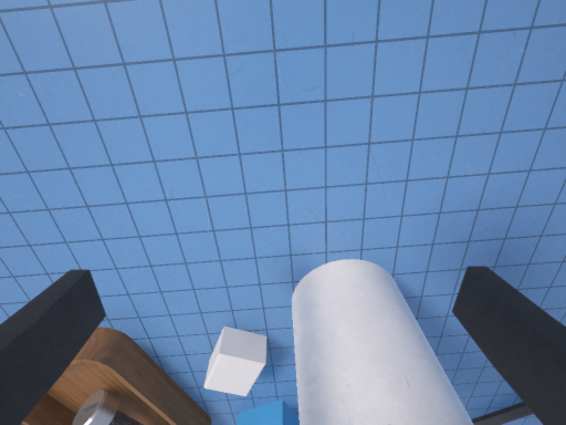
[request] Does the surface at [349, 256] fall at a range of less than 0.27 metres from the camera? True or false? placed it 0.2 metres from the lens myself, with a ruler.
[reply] True.
